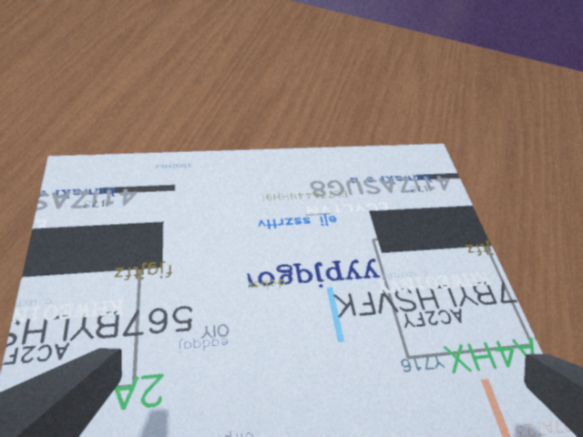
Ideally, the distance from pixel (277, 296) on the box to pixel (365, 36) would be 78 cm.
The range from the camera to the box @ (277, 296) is 20 cm.
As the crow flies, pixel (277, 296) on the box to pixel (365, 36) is 28 cm.
